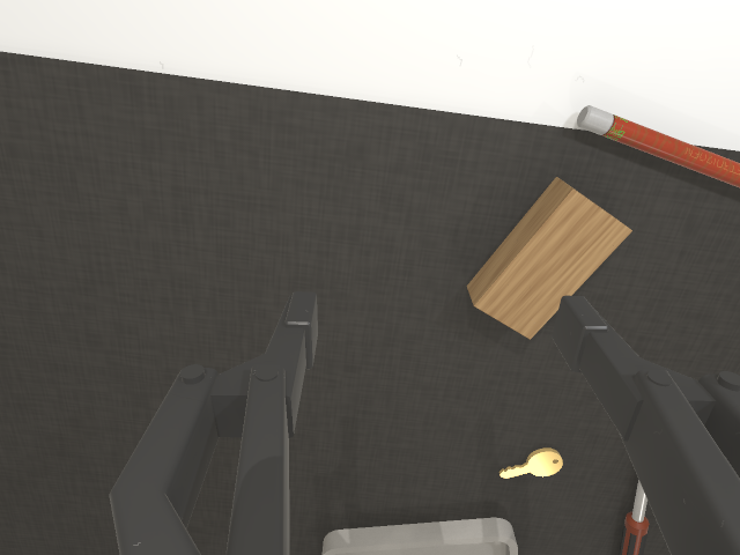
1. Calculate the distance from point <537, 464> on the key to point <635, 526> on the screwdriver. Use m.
0.091
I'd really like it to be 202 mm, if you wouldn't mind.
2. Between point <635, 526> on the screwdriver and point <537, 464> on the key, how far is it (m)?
0.091
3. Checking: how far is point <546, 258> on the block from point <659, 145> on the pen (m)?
0.074
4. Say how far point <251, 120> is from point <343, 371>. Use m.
0.158
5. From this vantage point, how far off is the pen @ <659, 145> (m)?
0.227
